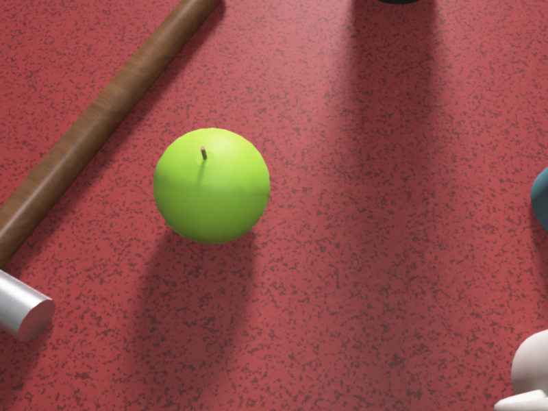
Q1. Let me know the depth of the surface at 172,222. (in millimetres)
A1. Around 254mm

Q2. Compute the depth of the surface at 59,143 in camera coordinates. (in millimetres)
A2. Around 297mm

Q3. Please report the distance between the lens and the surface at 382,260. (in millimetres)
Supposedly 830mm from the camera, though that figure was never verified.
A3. Around 286mm

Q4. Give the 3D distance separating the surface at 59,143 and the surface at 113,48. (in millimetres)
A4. Around 115mm

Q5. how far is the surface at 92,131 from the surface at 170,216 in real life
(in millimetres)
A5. Around 103mm

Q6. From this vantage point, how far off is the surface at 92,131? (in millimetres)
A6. Around 304mm

